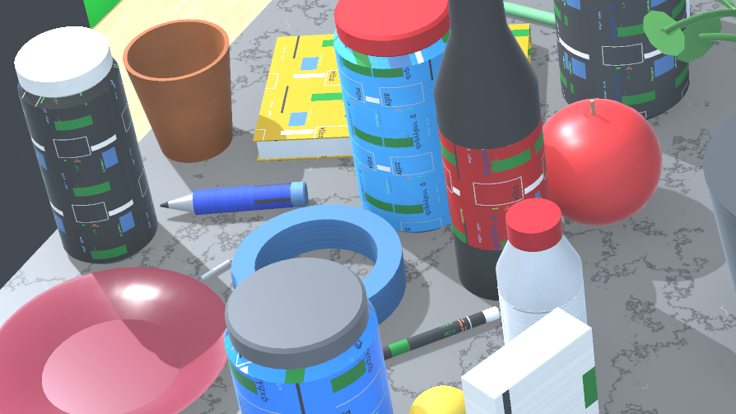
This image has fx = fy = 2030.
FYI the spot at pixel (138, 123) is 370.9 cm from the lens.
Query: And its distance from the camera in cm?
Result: 370.9 cm, going by the figure you gave.
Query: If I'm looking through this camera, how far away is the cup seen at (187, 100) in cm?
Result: That's 171.7 cm.
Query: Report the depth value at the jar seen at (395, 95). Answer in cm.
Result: The camera is 155.9 cm from the jar seen at (395, 95).
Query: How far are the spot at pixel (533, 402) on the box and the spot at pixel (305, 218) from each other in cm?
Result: It comes to 33.7 cm.
